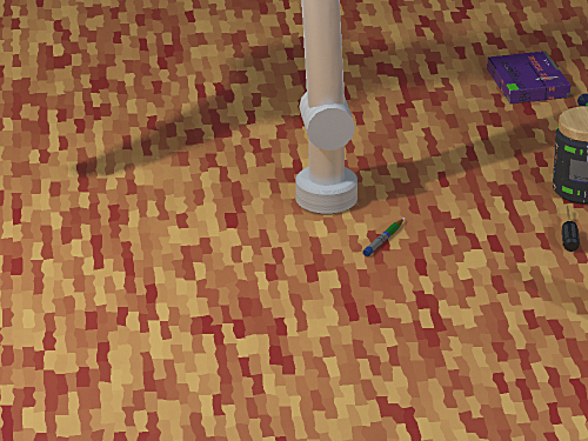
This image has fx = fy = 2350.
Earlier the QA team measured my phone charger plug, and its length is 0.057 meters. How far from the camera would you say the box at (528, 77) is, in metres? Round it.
3.3 meters

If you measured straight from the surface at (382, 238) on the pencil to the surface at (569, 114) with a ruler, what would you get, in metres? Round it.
0.3 meters

